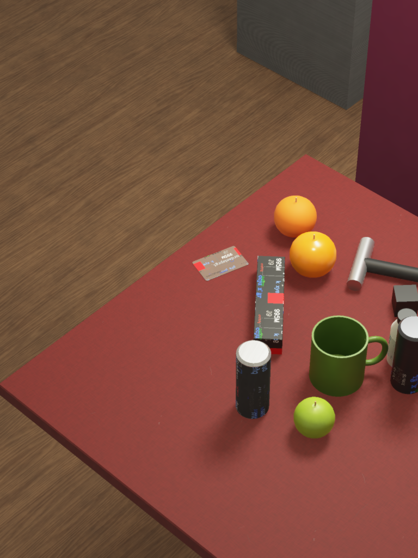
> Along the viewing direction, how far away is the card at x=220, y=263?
2.22 metres
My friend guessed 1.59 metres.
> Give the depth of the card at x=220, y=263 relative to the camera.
2.22 metres
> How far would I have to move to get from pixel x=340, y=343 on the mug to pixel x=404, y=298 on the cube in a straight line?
0.15 metres
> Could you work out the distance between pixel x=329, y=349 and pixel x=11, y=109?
2.06 metres
